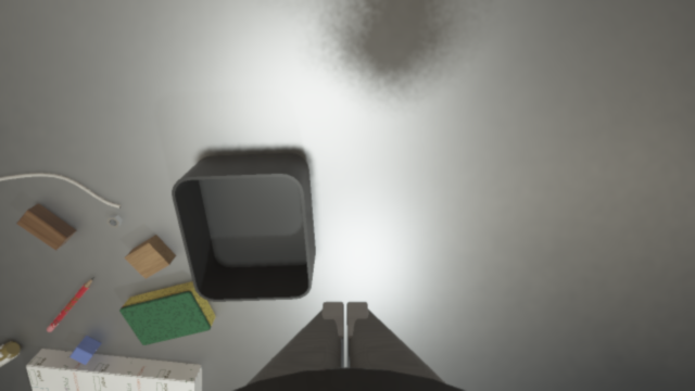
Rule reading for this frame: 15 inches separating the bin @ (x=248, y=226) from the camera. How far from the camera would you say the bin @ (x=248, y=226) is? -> 15 inches
